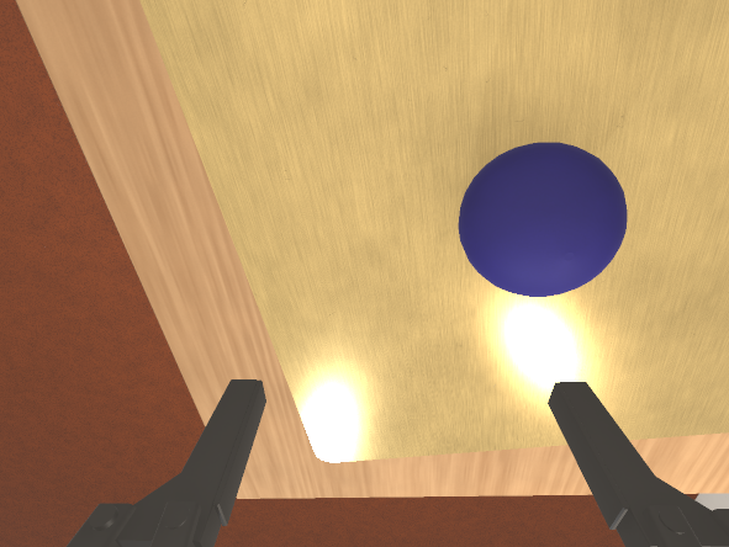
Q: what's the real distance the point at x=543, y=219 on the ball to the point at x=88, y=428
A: 217.5 centimeters
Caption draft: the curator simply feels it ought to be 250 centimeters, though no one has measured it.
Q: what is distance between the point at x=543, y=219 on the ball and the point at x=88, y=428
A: 217.5 centimeters
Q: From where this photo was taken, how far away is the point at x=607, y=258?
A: 13.7 centimeters
